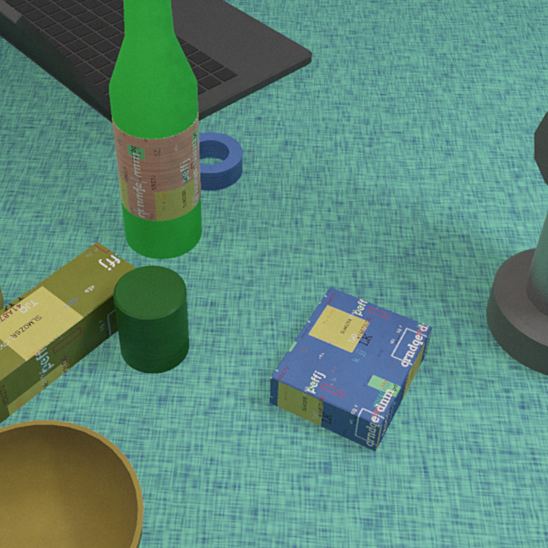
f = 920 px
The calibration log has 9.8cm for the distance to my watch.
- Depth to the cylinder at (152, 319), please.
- Roughly 57.7cm
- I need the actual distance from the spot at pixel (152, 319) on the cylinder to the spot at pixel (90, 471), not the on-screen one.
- Roughly 10cm
